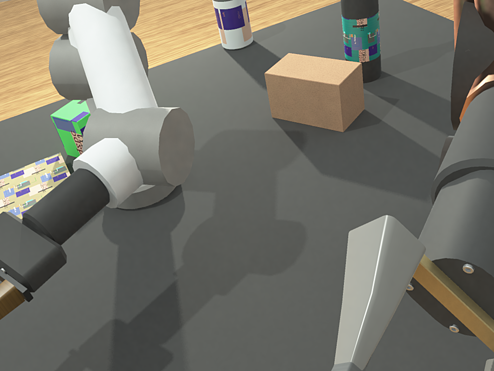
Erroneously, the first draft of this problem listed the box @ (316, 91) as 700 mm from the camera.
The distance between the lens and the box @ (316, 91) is 879 mm.
